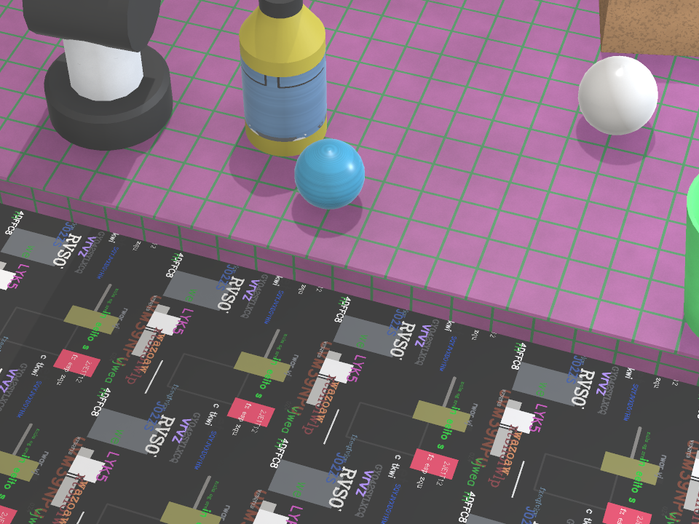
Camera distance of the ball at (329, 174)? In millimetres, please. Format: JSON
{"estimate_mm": 1110}
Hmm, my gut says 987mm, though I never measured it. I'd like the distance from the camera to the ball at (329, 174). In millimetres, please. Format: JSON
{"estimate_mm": 1110}
